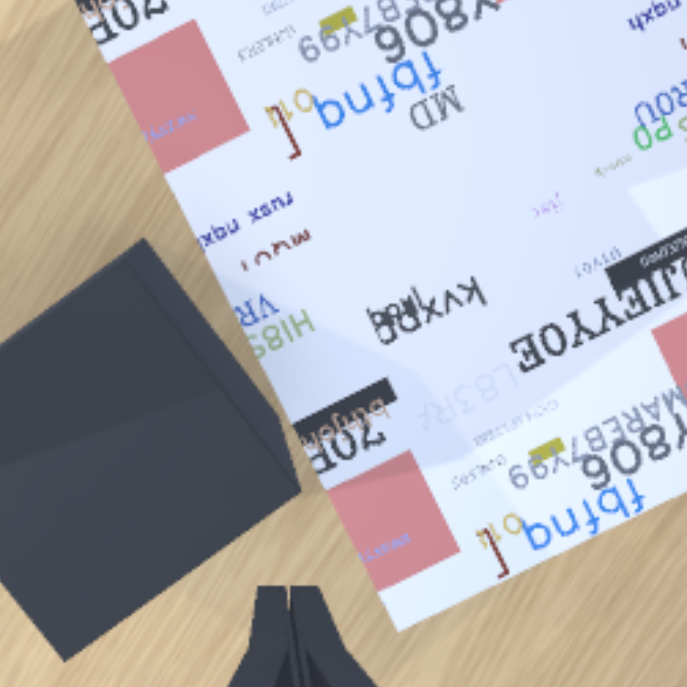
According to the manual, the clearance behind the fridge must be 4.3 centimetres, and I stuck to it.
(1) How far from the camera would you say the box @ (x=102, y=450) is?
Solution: 22.6 centimetres.
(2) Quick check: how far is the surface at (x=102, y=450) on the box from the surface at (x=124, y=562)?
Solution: 3.4 centimetres.
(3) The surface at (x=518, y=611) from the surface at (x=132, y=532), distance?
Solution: 17.3 centimetres.
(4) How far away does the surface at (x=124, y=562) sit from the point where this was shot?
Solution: 23.4 centimetres.
